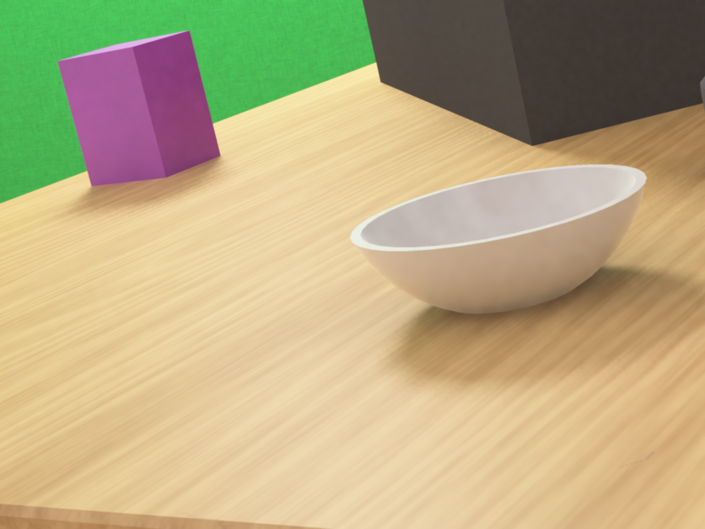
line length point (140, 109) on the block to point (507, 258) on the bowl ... 46 cm
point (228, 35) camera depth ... 306.2 cm
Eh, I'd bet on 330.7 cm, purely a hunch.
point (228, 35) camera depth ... 306.2 cm
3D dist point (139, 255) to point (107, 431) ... 23 cm
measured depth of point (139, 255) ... 59.8 cm
